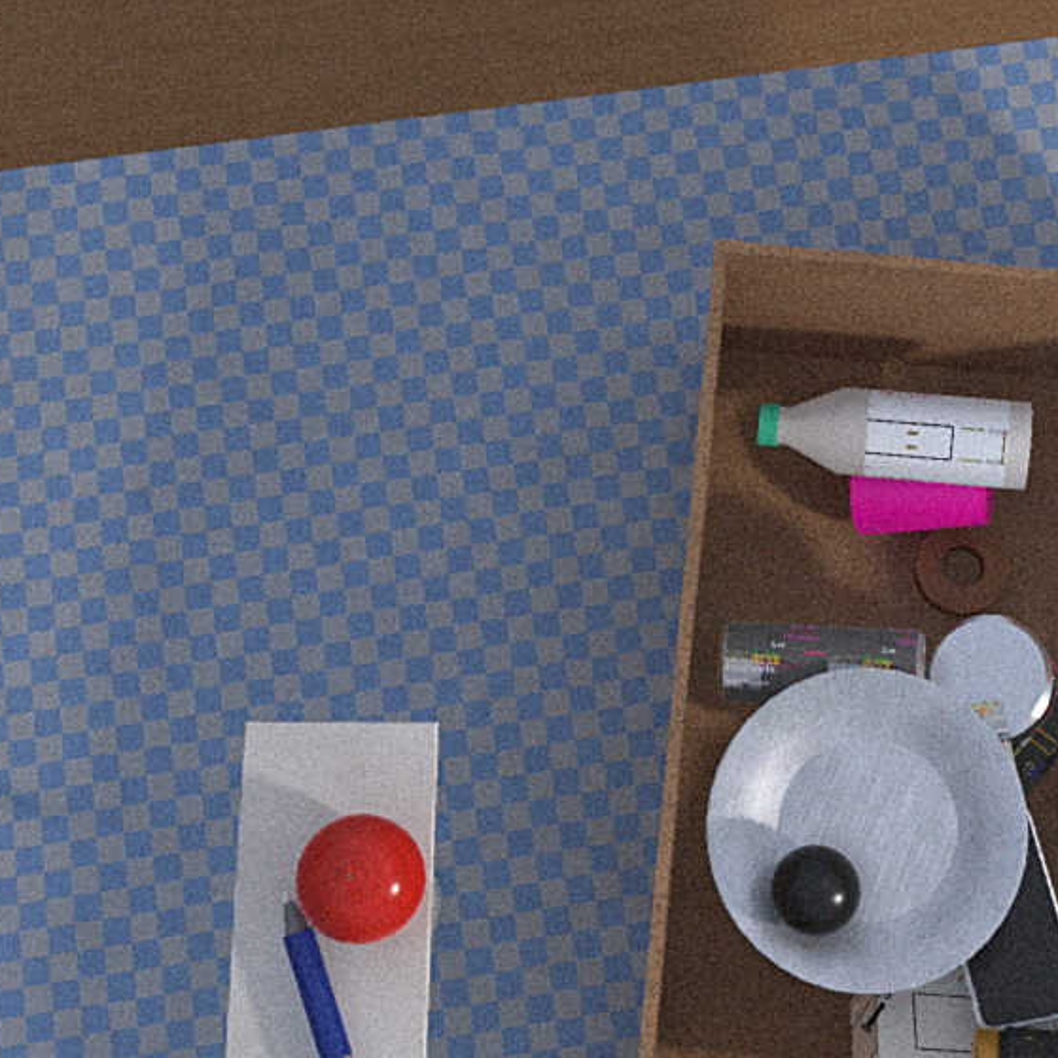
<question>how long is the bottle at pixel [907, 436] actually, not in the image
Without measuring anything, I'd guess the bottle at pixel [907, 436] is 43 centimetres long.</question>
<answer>Approximately 19 centimetres</answer>
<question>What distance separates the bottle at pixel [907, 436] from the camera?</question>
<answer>Approximately 135 centimetres</answer>
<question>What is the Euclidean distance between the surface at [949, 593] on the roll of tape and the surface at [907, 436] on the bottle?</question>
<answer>Approximately 15 centimetres</answer>
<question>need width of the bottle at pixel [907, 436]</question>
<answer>Approximately 6 centimetres</answer>
